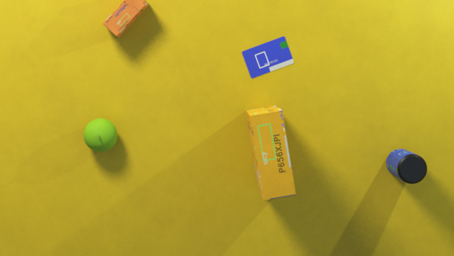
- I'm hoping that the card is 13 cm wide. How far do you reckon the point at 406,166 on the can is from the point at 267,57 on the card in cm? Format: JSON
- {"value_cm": 34}
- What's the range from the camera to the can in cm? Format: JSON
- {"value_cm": 194}
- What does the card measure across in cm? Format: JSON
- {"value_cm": 5}
